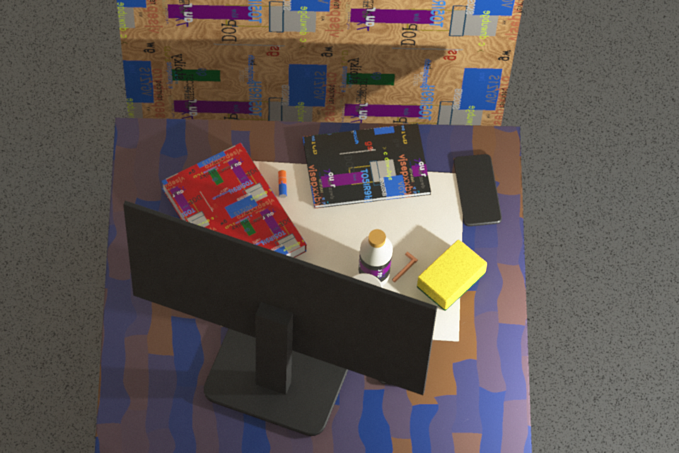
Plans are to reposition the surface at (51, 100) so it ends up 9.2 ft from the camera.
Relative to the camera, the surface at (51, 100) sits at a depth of 16.4 ft.
